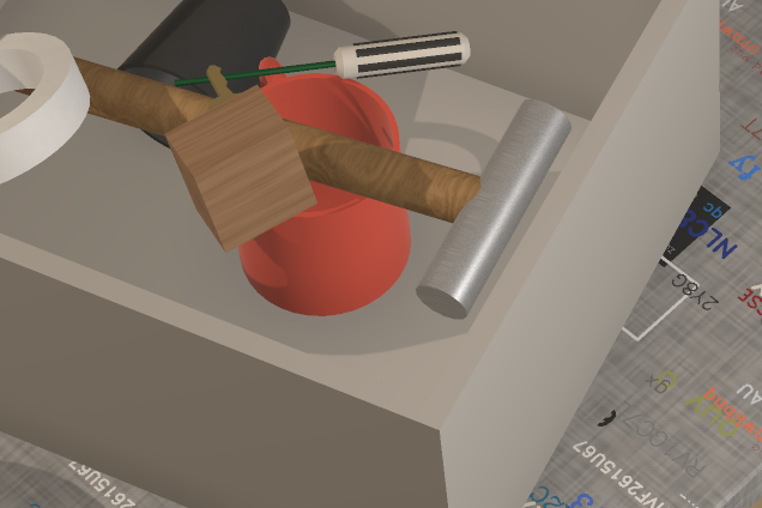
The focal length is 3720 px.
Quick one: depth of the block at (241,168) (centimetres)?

~173 cm

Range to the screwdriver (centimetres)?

~184 cm

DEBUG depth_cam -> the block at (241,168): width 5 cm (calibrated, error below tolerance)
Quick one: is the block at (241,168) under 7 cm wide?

Yes

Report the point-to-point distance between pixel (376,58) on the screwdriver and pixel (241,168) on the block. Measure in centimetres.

~13 cm

